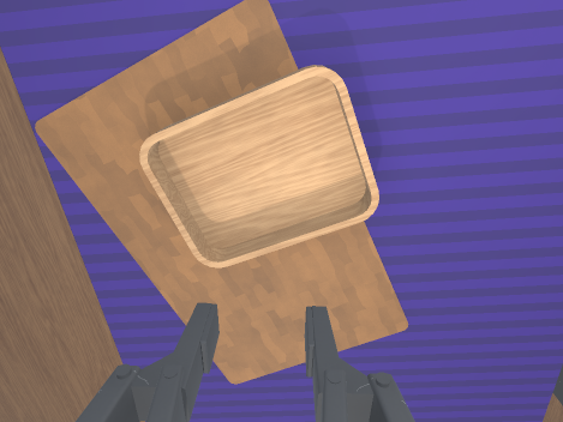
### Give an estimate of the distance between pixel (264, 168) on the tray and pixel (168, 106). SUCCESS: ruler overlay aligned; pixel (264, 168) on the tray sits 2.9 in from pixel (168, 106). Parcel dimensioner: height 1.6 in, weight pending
2.9 in.

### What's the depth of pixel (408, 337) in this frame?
12 in.

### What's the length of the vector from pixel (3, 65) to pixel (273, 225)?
31 in.

